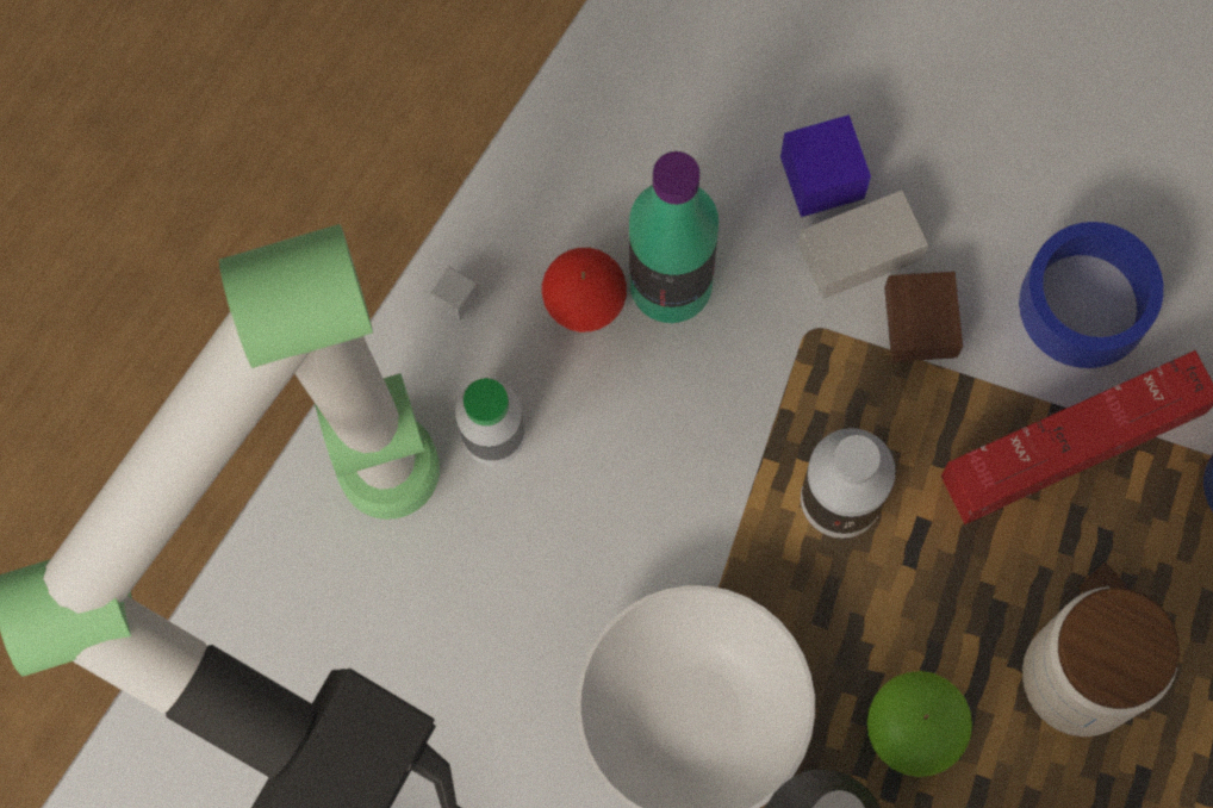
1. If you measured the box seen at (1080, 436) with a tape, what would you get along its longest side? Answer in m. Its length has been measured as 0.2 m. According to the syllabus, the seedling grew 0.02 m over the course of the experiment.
0.2
